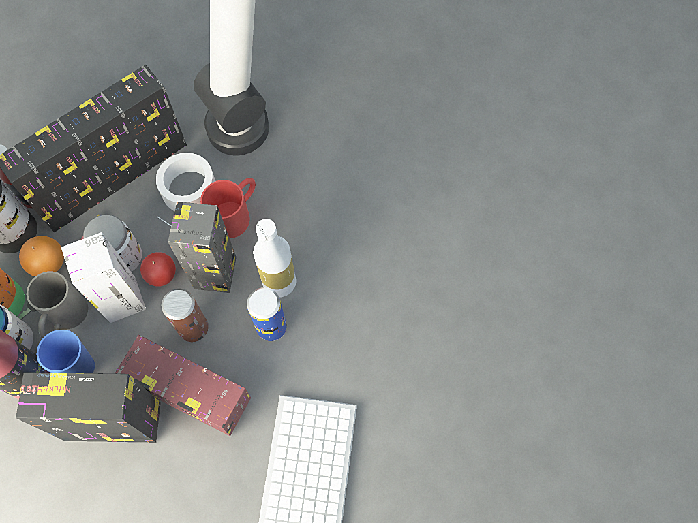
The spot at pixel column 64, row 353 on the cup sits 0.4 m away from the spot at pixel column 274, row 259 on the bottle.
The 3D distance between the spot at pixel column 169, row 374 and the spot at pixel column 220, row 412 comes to 0.1 m.
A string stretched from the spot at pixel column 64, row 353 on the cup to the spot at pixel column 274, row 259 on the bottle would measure 0.4 m.
